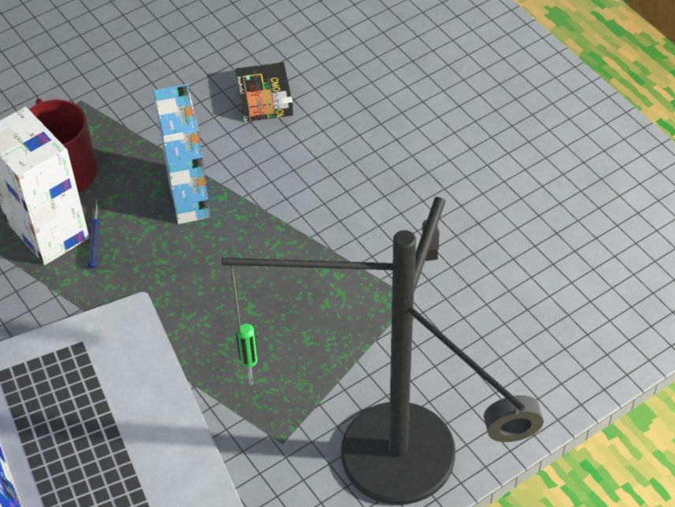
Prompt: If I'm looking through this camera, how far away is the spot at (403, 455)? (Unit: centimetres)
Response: 169

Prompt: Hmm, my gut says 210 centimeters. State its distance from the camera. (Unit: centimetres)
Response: 169

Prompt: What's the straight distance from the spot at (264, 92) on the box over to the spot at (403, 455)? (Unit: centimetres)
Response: 61

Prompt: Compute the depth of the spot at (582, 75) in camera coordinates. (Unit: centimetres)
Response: 209

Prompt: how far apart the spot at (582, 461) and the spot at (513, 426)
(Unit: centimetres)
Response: 138

